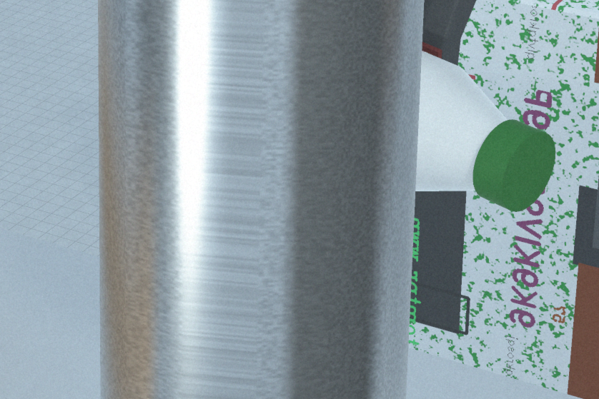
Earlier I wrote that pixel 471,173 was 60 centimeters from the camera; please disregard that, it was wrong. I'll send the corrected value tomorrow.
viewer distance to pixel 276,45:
32 centimeters
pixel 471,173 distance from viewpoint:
69 centimeters
